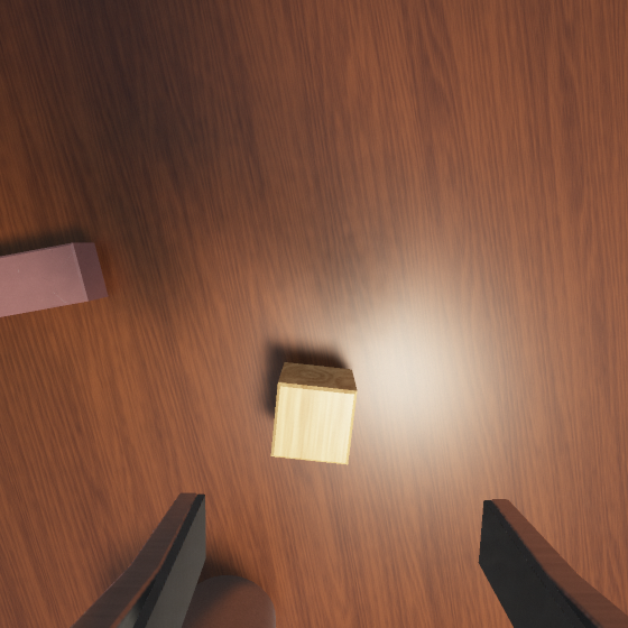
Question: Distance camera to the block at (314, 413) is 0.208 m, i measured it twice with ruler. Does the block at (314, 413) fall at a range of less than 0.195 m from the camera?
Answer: No.

